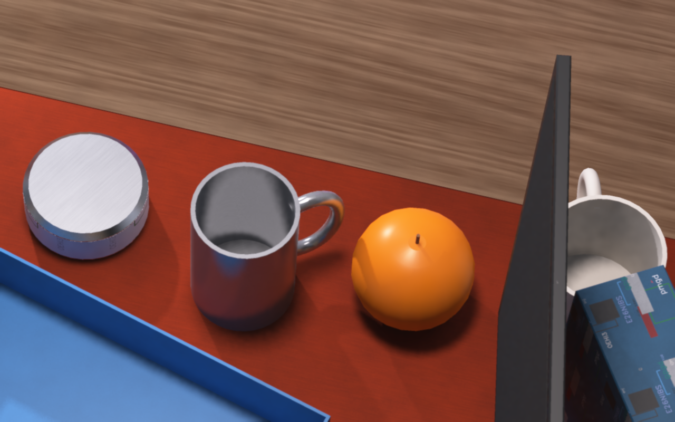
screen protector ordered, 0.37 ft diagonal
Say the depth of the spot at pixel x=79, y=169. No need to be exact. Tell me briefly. The spot at pixel x=79, y=169 is at a depth of 6 ft.
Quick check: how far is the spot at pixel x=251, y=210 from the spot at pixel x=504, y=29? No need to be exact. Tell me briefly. Going straight from the spot at pixel x=251, y=210 to the spot at pixel x=504, y=29 covers 3 ft.
